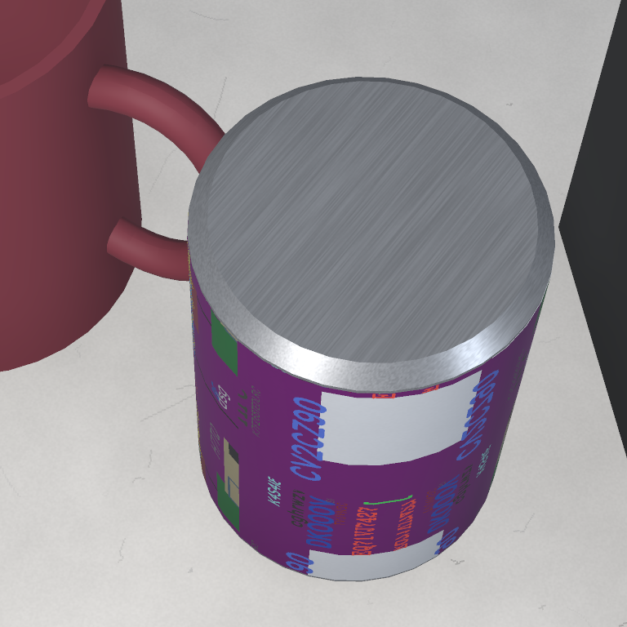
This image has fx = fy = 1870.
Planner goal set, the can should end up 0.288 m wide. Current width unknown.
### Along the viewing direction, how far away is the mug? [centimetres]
41.9

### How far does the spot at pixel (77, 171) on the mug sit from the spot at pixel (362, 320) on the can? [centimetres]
9.4

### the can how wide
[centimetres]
7.3

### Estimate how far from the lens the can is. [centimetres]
36

